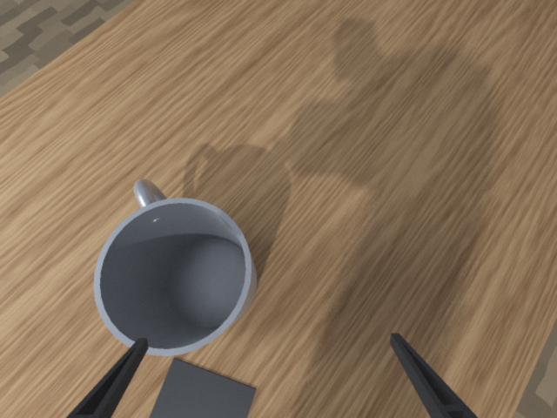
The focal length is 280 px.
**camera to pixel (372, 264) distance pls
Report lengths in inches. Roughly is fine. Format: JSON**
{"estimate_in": 10}

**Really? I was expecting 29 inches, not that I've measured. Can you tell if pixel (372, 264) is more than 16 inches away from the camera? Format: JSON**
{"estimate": false}

